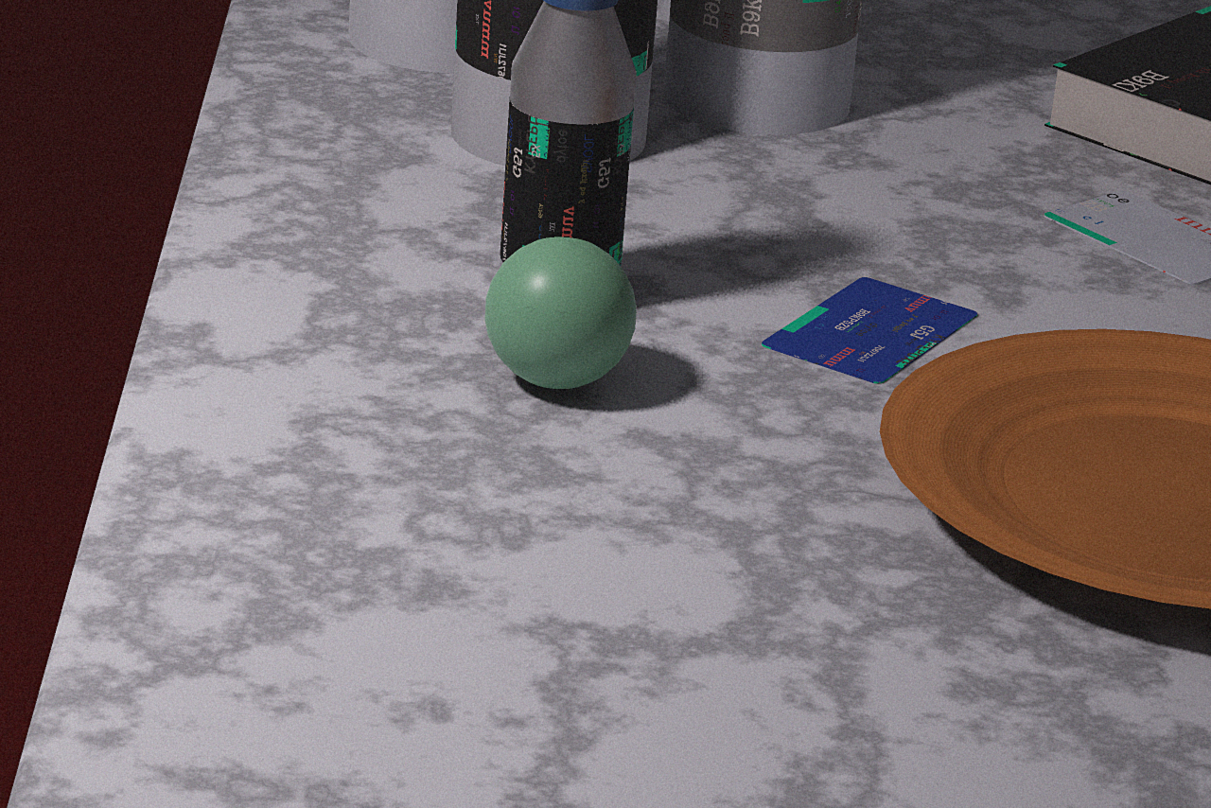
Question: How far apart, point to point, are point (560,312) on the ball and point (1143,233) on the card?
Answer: Just about 32.9 centimetres.

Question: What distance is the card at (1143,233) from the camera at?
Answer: Its depth is about 134.8 centimetres.

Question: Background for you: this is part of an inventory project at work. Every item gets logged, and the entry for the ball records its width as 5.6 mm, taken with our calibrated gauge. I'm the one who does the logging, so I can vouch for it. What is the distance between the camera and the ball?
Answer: It's 113.7 centimetres away.

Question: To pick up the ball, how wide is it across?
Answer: 5.6 mm can't be right. It looks like about 5.6 centimetres.

